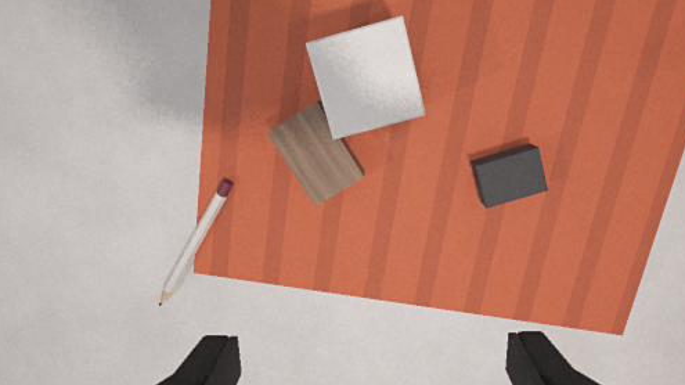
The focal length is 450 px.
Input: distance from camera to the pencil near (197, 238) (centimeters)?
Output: 33.2 cm
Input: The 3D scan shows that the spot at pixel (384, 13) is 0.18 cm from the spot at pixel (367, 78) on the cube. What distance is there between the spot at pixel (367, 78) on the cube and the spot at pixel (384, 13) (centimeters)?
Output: Roughly 7 cm. The 0.18 cm figure must have the wrong number or unit.
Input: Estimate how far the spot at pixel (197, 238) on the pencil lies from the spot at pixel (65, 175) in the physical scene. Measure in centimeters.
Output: 10.4 cm
